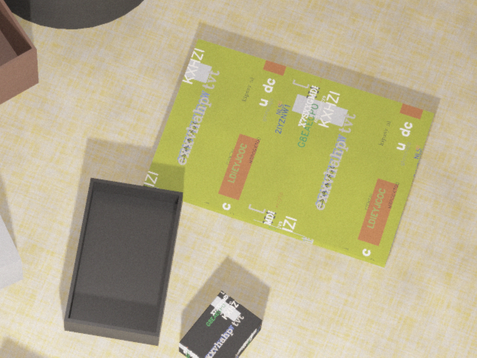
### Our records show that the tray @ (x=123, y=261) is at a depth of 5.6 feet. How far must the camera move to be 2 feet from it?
3.6 feet

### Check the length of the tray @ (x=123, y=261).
0.4 feet

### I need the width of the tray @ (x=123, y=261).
0.2 feet

